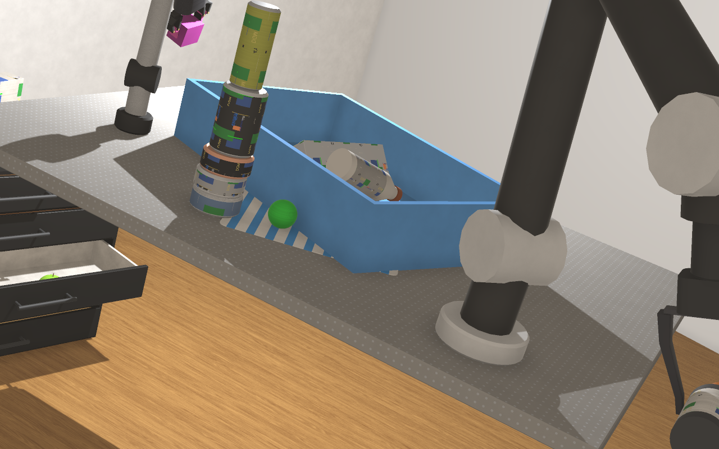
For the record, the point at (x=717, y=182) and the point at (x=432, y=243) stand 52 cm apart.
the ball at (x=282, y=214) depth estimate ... 114.9 cm
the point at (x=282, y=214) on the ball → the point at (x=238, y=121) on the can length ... 12.3 cm
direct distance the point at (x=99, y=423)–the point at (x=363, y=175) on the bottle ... 94.7 cm
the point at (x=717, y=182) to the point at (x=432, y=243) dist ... 52 cm
